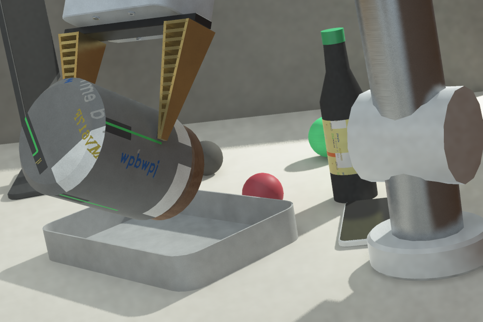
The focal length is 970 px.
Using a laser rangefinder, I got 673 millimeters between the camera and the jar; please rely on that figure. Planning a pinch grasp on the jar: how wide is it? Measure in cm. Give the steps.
Depth = 67.3 cm (given)
Edge pixels: (91, 207), (132, 99)
Apparent size = sqrt((132 - 91)**2 + (207 - 99)**2) = 116 px
Physical size = depth * apparent size / focal length = 67.3 * 116 / 970 = 8.0 cm
